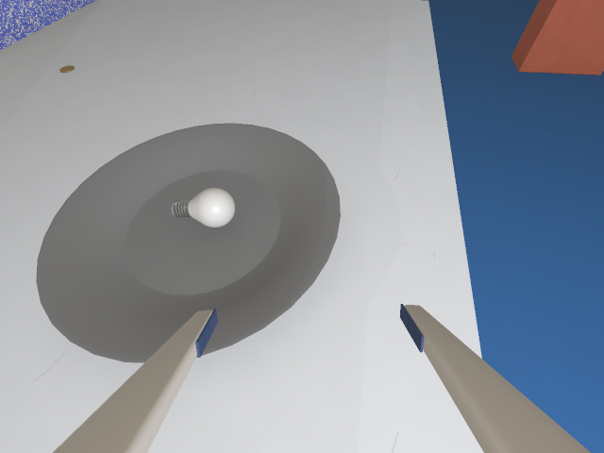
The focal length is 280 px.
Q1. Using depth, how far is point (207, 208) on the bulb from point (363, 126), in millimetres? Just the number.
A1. 199

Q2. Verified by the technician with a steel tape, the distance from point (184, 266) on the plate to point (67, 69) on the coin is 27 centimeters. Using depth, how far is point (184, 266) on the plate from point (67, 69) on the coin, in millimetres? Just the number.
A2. 270

